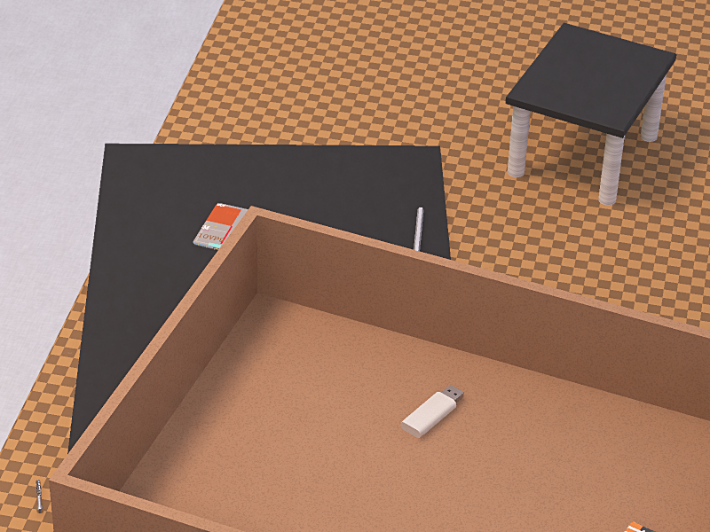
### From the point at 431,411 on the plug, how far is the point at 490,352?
About 0.08 metres, straight-line.

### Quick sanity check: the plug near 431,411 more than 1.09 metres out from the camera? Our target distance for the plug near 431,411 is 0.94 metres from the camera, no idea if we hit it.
Yes.

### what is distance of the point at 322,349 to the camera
Around 1.46 metres.

